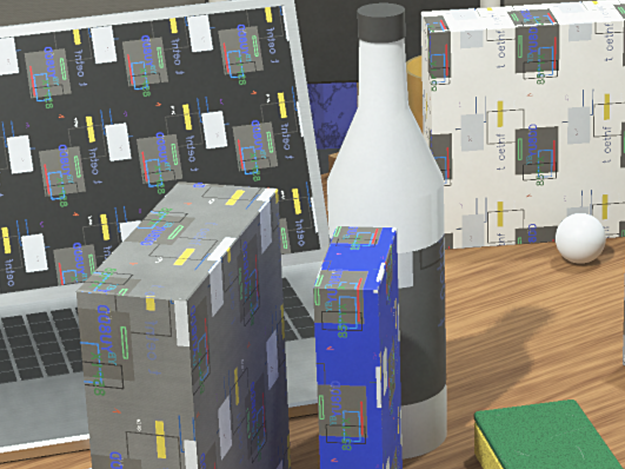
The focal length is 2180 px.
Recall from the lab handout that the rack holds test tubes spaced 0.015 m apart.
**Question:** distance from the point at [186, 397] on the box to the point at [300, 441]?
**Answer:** Roughly 0.28 m.

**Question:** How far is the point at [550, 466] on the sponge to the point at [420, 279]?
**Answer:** Roughly 0.15 m.

